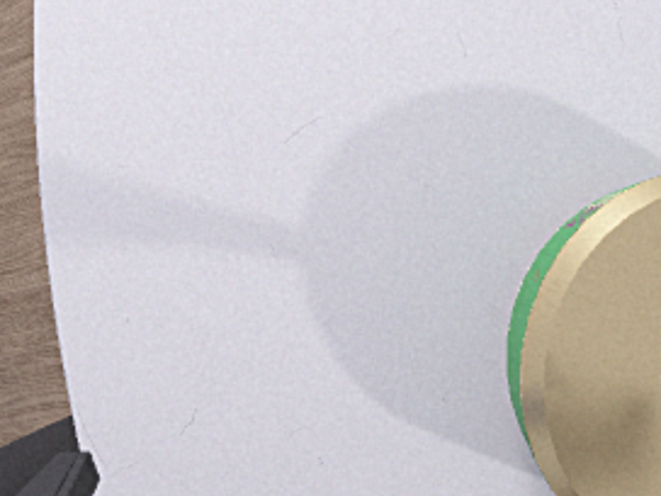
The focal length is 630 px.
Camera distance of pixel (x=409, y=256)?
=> 15.2 cm
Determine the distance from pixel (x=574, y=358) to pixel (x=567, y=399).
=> 0.8 cm
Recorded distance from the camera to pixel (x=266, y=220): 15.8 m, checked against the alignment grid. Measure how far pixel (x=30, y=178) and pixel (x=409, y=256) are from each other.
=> 86.4 cm
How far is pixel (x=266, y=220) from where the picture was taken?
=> That 15.8 m doesn't fit this picture. I'd estimate 15.8 cm.
